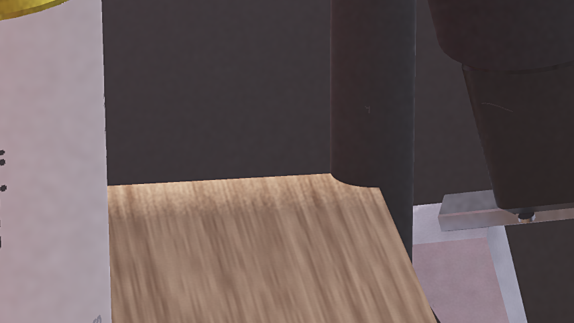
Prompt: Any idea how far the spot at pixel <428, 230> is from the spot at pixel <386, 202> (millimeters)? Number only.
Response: 116

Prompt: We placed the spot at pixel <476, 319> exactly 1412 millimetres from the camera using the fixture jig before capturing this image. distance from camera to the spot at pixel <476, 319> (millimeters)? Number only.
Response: 1412

